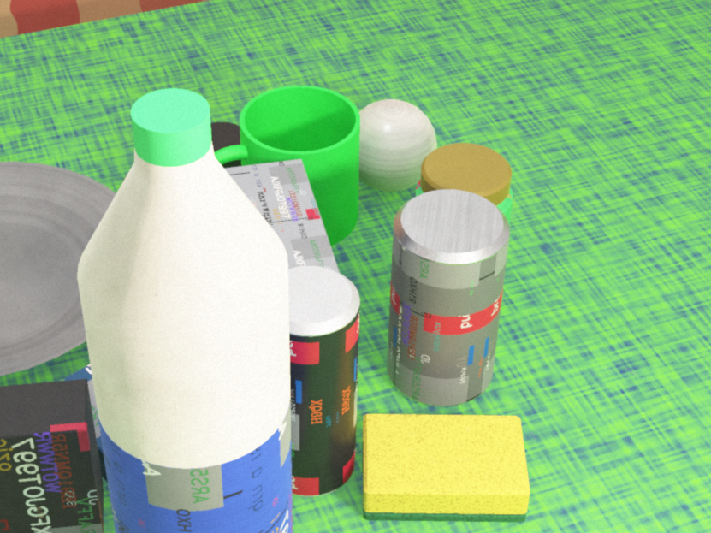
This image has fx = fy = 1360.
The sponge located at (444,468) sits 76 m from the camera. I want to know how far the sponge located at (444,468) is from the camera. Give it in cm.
It looks closer to 75.8 cm, so I'd double-check that 76 m.

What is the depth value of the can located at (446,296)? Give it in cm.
76.5 cm.

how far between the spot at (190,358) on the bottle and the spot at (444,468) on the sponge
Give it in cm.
25.5 cm.

